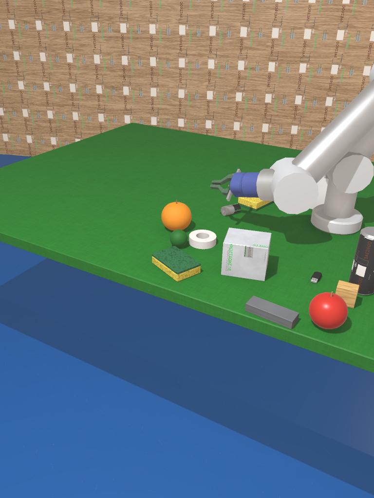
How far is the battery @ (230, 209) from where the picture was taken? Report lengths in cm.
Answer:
It's 122.2 cm away.
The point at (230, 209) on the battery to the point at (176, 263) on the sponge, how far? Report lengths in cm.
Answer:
About 33.2 cm, straight-line.
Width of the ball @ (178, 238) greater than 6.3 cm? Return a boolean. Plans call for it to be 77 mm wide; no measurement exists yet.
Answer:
false
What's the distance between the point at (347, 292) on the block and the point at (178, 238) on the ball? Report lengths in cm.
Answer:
Roughly 39.2 cm.
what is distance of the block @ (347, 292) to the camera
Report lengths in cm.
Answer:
Depth: 85.8 cm.
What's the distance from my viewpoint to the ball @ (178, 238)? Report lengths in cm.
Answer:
The camera is 104.2 cm from the ball @ (178, 238).
